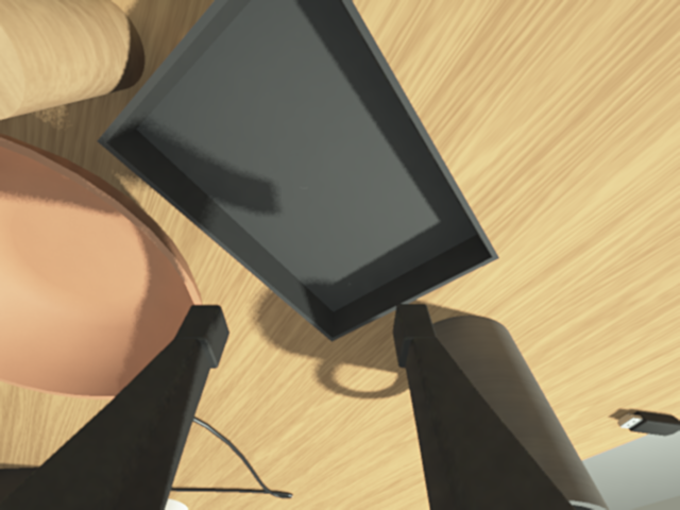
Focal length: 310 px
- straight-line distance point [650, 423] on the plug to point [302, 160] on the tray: 32 centimetres.
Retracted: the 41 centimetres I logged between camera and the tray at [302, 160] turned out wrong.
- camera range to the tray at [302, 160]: 13 centimetres.
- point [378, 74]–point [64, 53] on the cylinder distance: 9 centimetres.
